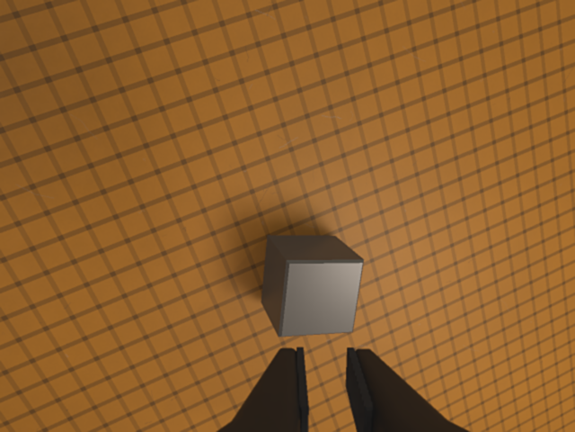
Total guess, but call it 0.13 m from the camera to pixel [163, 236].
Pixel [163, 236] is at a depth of 0.172 m.
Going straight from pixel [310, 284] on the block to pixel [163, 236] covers 0.061 m.
